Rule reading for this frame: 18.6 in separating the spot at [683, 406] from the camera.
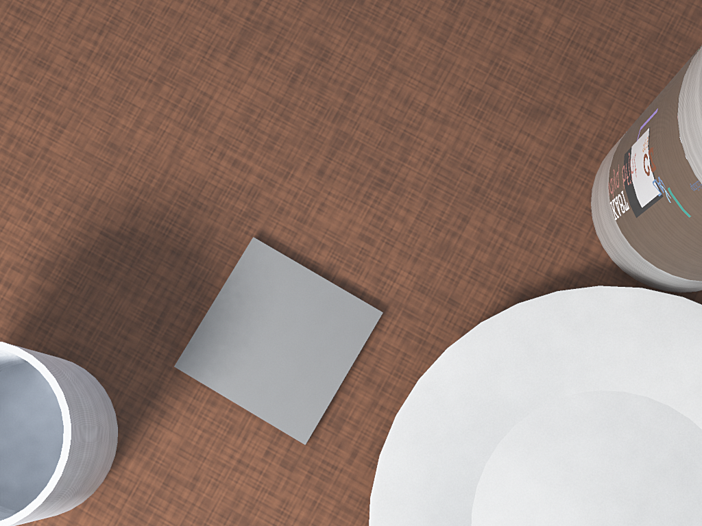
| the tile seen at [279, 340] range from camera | 18.8 in |
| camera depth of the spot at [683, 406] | 18.6 in |
